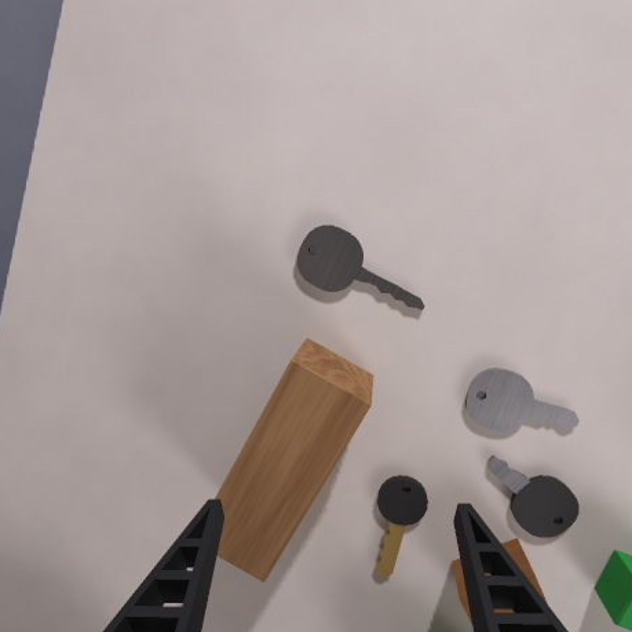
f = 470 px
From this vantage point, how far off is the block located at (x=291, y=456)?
About 17.9 cm.
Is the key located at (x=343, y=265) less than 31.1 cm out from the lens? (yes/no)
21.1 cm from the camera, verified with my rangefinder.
Yes.
